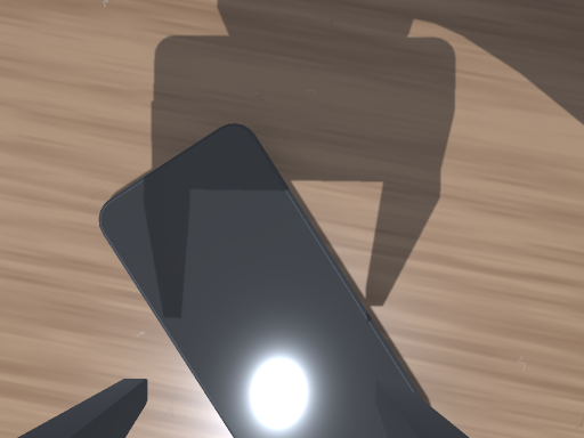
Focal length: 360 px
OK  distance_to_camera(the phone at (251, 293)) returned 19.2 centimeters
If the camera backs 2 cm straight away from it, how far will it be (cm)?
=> That would be 21.2 cm.
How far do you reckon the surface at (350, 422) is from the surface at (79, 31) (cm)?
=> It comes to 26.3 cm.
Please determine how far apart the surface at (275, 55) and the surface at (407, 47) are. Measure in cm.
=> It comes to 7.3 cm.
